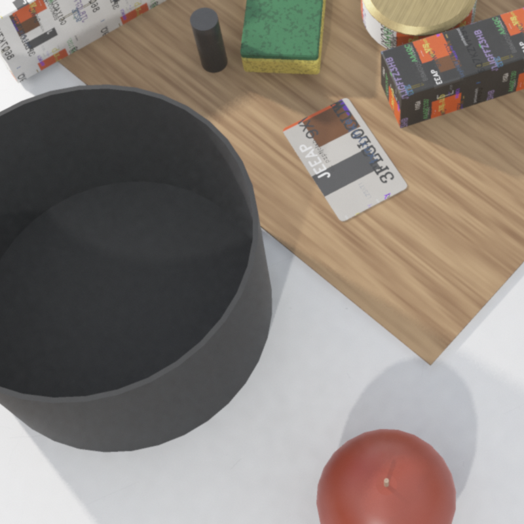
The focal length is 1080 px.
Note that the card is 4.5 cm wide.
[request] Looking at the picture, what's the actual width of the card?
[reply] 4.5 cm
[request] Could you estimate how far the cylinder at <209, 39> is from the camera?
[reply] 63.3 cm from the camera.
